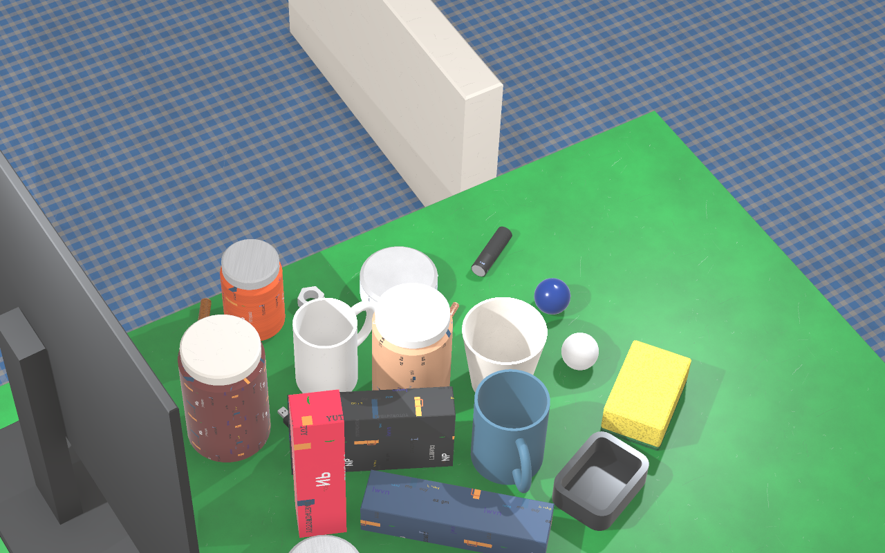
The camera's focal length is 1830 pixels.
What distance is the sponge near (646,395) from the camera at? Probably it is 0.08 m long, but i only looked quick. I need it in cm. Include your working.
True span ≈ 10.6 cm
Edges: (627, 440), (663, 349)
Span in pixels = √((663 - 627)² + (440 - 349)²) = 98 px
Distance = focal length × true span / span in pixels = 1830 × 10.6 / 98 = 197.9 cm
